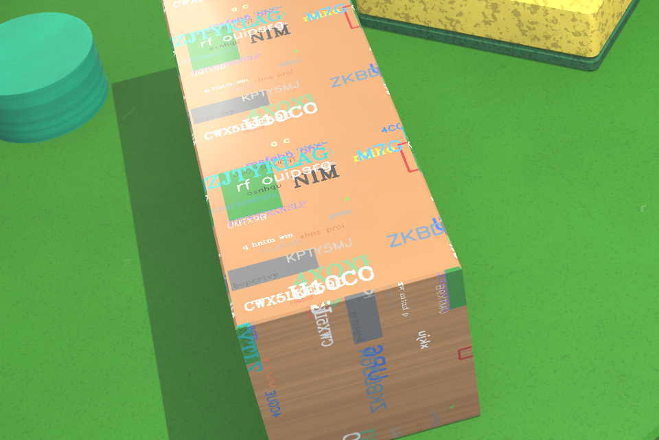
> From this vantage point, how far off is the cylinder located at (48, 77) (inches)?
~23 in
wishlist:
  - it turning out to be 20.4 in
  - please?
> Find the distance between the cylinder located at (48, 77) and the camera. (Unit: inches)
~23 in
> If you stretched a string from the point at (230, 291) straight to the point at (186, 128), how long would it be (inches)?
~7.4 in
